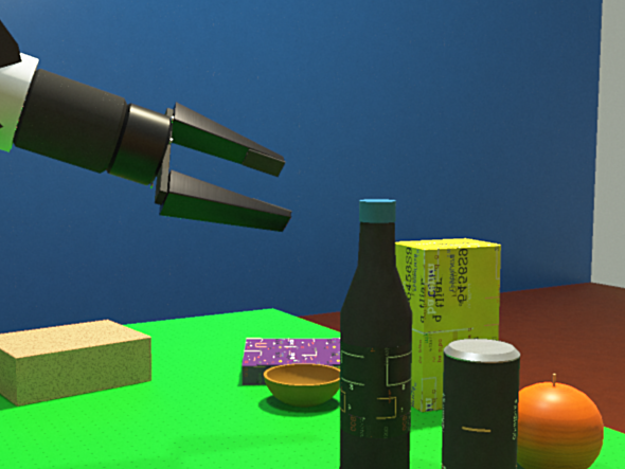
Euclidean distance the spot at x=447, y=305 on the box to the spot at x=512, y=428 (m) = 0.29
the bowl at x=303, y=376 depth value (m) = 0.916
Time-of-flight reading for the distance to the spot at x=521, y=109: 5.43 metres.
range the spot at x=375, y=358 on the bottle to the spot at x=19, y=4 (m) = 3.589
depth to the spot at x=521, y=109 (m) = 5.43
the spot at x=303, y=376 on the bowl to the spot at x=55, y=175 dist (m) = 3.25
